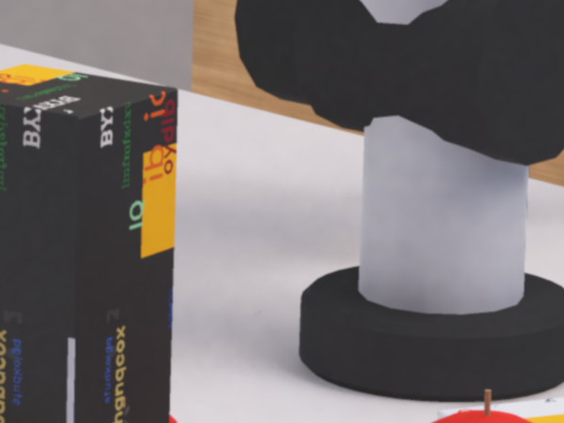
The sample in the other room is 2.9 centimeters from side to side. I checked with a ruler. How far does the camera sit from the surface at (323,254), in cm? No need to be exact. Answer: 237
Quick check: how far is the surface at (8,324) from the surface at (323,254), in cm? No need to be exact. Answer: 61
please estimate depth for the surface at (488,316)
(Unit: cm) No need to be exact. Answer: 212
